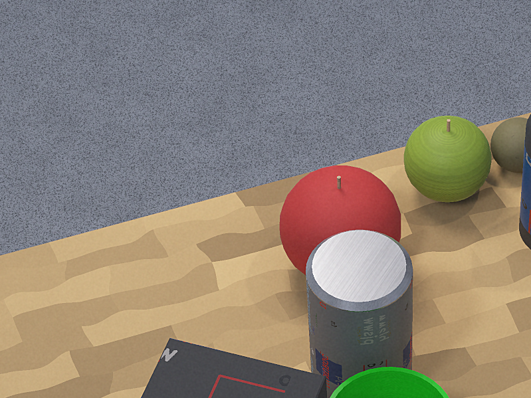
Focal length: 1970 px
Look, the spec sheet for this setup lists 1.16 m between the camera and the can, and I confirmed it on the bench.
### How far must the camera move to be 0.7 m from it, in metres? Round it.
0.46 m.

